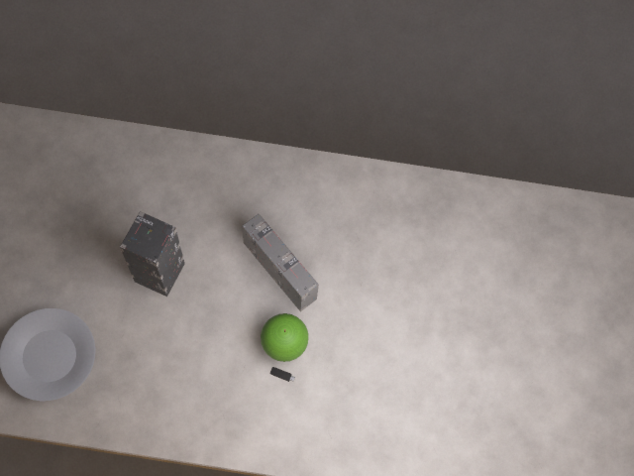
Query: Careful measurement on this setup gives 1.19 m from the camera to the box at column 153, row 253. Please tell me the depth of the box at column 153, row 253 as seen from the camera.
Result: 1.19 m.
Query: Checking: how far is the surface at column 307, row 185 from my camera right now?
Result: 1.37 m.
